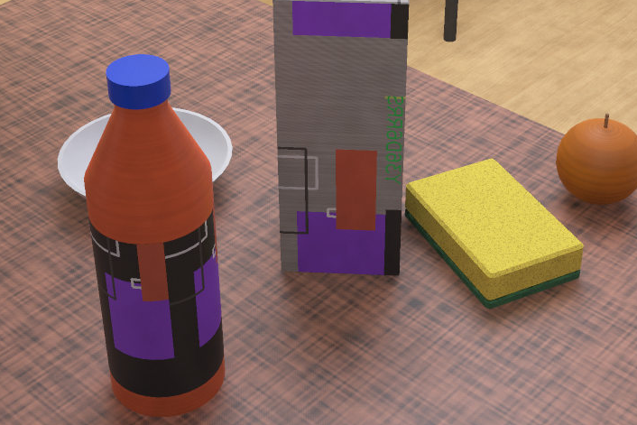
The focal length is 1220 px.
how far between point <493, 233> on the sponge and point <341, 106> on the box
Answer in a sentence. Measured point to point, point <493, 233> on the sponge and point <341, 106> on the box are 0.136 metres apart.
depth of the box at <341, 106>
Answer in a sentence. Measured from the camera, the box at <341, 106> is 0.7 metres away.
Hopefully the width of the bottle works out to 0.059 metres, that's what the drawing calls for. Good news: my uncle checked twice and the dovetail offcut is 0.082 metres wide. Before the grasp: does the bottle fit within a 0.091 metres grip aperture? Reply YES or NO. YES
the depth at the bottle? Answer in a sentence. Along the camera's viewing axis, the bottle is 0.603 metres out.
